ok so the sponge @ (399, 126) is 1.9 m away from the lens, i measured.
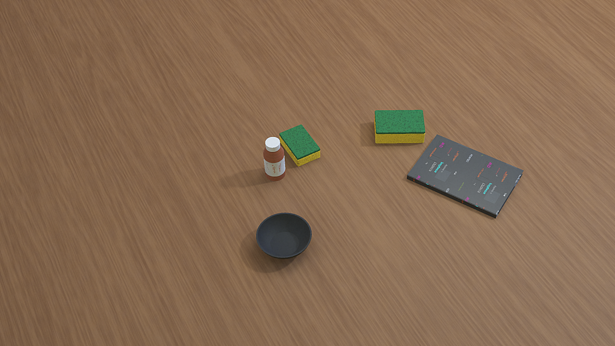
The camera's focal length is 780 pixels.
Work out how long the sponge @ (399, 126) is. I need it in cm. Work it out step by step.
Depth ≈ 190.0 cm (as stated)
Edges: (374, 126), (424, 126)
Span in pixels = 424 − 374 = 50 px
Actual span = depth × span in pixels ÷ focal length = 190.0 × 50 ÷ 780 = 12.2 cm
